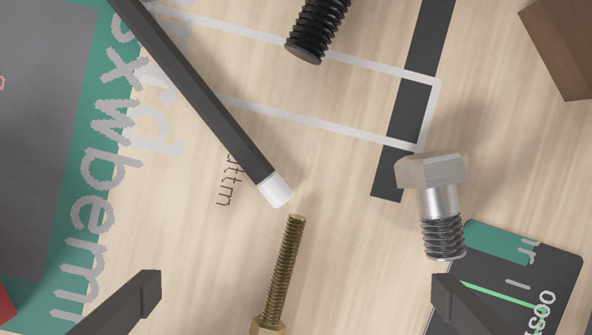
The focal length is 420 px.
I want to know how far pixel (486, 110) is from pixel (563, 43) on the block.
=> Roughly 35 millimetres.
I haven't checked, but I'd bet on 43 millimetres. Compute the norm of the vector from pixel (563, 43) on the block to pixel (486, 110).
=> Roughly 35 millimetres.
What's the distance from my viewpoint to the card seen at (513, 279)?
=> Roughly 177 millimetres.
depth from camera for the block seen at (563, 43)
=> Roughly 154 millimetres.
